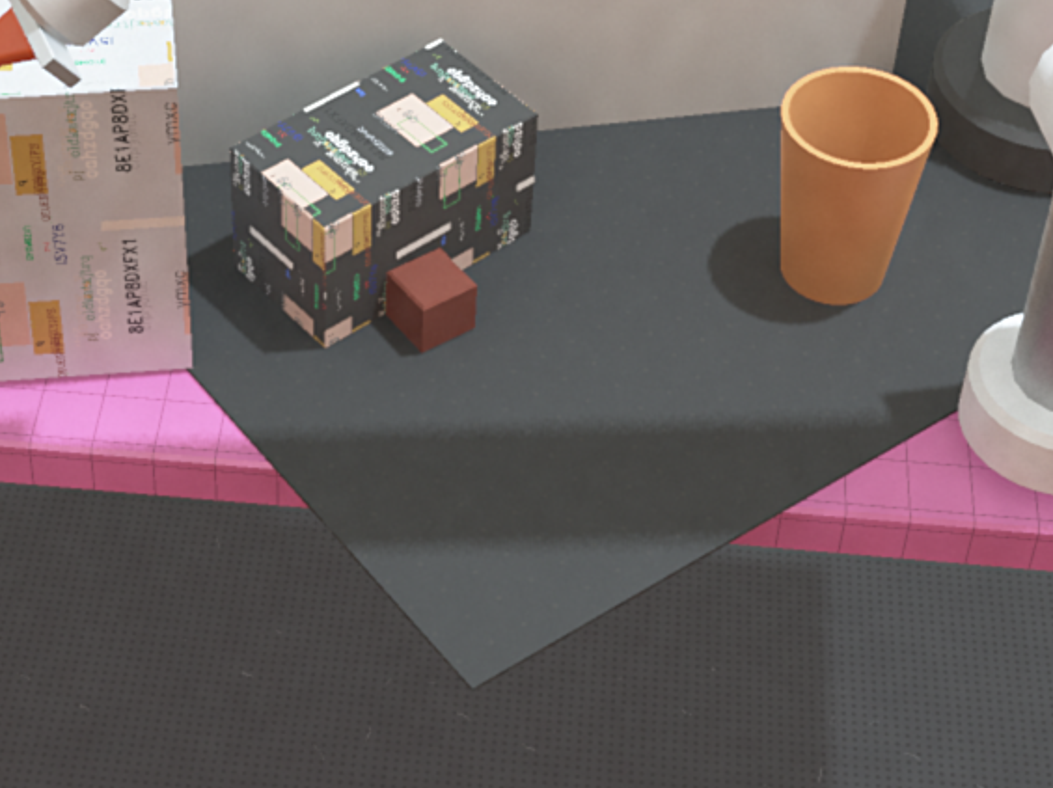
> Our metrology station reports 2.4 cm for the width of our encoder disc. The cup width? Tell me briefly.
That'd be about 5.9 cm.
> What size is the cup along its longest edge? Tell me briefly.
Probably 10.7 cm.
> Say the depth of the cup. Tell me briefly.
It's roughly 115.9 cm from the lens.
